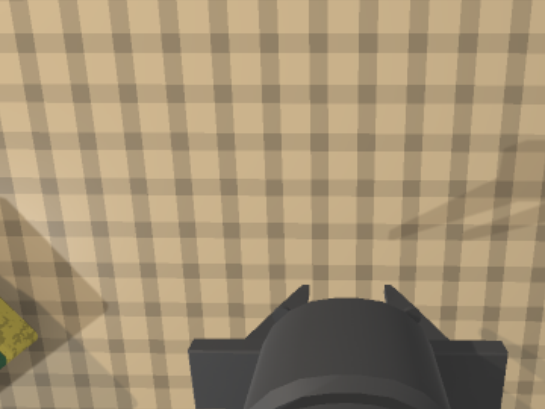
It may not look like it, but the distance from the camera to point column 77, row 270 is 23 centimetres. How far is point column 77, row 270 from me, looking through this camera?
23 centimetres
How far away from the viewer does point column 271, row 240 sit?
20.6 centimetres
